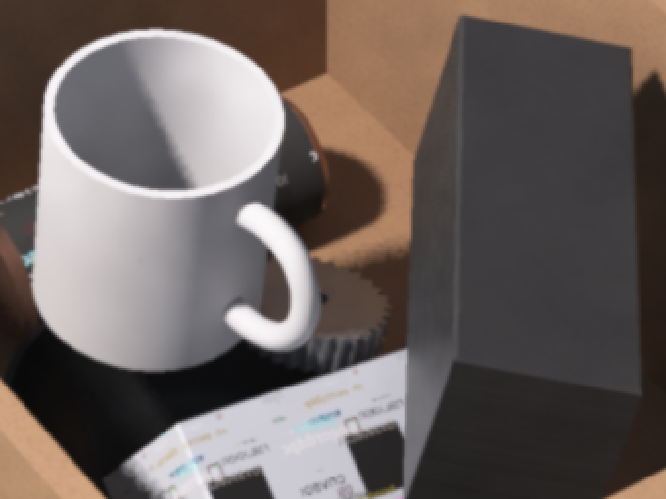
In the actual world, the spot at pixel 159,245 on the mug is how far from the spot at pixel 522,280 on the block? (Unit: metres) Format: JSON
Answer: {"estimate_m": 0.14}
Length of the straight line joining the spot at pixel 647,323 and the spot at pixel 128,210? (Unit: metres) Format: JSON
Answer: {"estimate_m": 0.23}
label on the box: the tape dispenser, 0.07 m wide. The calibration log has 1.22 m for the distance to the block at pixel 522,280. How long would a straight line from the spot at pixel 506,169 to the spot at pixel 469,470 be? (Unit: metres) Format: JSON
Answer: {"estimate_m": 0.1}
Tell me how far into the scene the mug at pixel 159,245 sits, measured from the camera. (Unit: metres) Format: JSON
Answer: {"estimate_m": 1.29}
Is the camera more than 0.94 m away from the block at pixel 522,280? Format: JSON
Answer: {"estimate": true}
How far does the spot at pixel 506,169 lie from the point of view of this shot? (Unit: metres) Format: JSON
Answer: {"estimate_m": 1.26}
